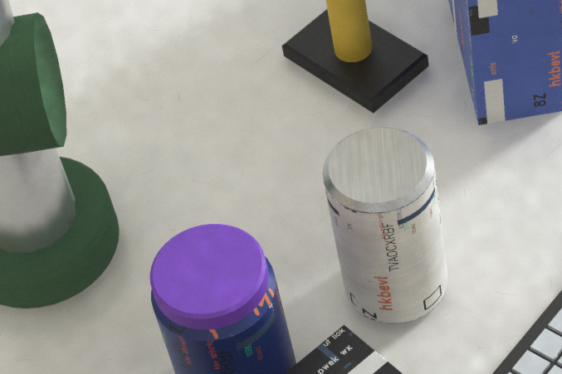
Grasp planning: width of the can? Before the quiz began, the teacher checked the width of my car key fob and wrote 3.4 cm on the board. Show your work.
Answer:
Distance from the camera ≈ 102.9 cm
Edges: (334, 234), (440, 216)
Apparent span = √((440 − 334)² + (234 − 216)²) = 108 px
Focal length ≈ 1710 px
Physical span = distance from the camera × apparent span / focal length = 102.9 × 108 / 1710 = 6.5 cm
